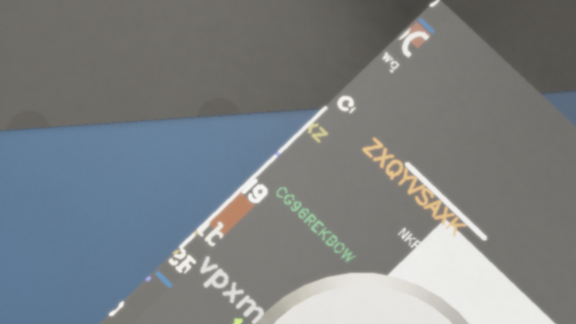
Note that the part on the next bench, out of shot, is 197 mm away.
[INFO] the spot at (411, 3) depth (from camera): 885 mm
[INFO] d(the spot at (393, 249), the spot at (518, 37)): 86 mm
